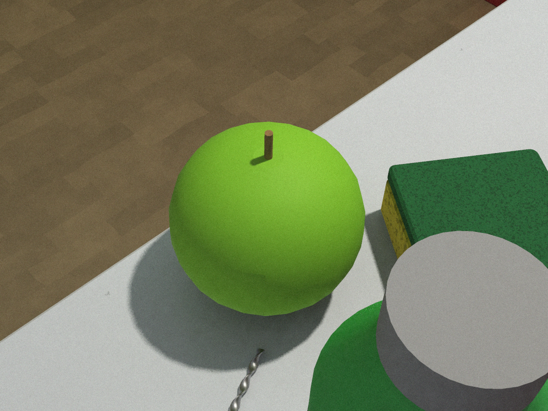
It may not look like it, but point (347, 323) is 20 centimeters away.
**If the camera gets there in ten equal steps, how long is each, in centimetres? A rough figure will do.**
2 centimeters

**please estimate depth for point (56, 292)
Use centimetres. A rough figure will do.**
168 centimeters

